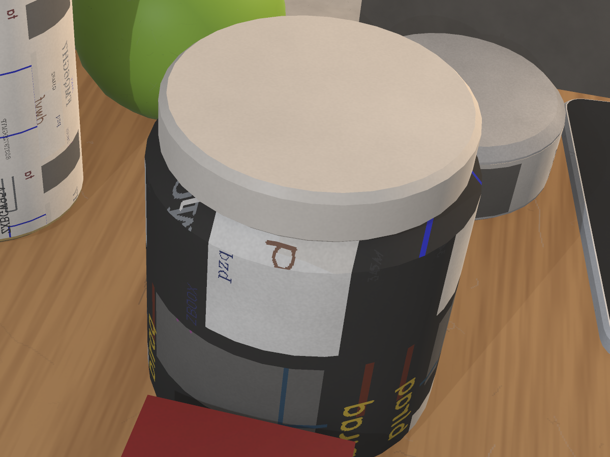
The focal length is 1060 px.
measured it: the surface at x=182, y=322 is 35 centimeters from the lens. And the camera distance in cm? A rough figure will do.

35 centimeters.

